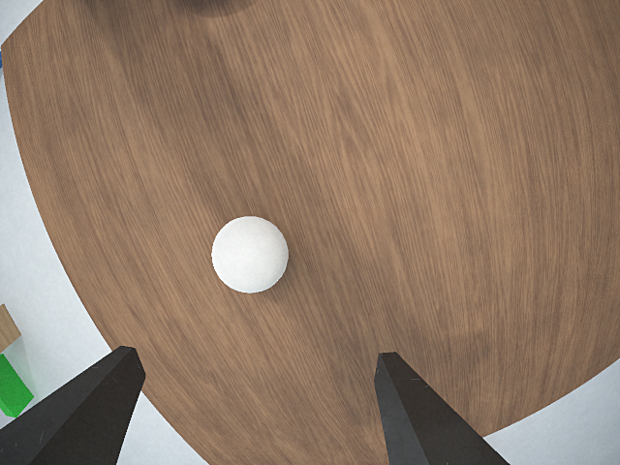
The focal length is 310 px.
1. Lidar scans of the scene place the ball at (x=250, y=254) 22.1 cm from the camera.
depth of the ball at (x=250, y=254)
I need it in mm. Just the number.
221
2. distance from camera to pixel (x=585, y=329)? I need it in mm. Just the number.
318
